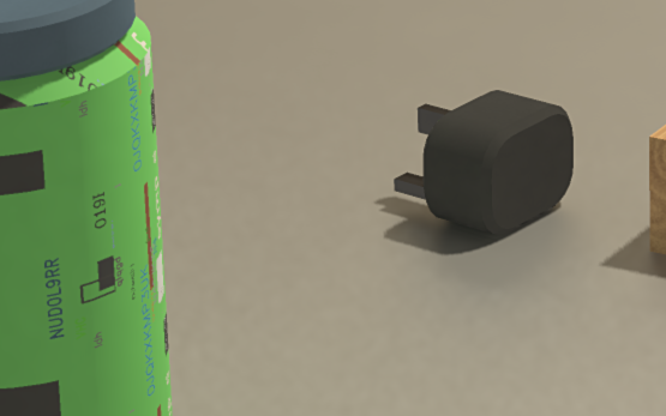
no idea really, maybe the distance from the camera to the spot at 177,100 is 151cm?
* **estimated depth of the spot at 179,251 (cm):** 118.4
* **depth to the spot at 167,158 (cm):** 125.1
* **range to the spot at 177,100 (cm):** 129.6
